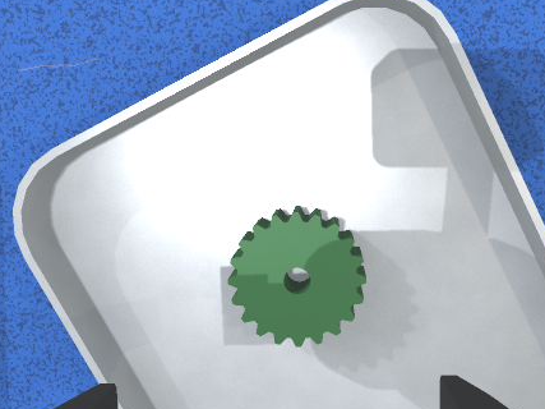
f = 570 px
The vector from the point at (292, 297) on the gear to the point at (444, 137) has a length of 91 mm.
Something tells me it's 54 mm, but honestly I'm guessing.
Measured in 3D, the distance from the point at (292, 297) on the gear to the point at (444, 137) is 91 mm.
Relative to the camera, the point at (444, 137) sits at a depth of 234 mm.
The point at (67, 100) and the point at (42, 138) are 20 mm apart.
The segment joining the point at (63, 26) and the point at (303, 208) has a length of 125 mm.
